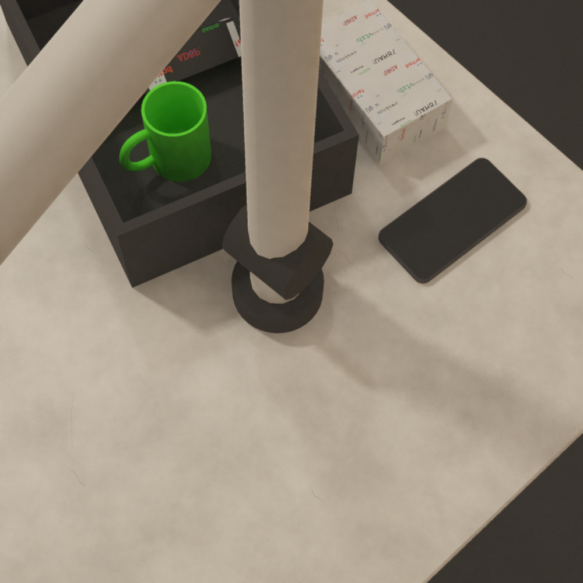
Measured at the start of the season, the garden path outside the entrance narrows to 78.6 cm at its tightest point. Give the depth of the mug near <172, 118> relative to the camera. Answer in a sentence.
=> The mug near <172, 118> has a depth from the camera of 122.2 cm.
